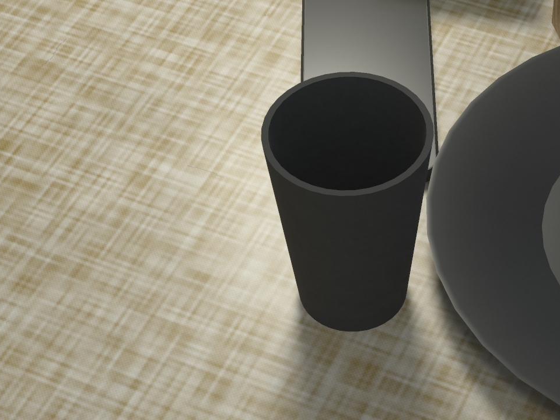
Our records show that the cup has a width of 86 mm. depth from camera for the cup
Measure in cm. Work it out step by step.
True span ~ 8.6 cm (given)
Edge pixels: (280, 218), (425, 182)
Span in pixels = sqrt((425 - 280)**2 + (218 - 182)**2) = 149 px
Focal length ~ 1560 px
Depth = focal length * true span / span in pixels = 1560 * 8.6 / 149 = 90.0 cm
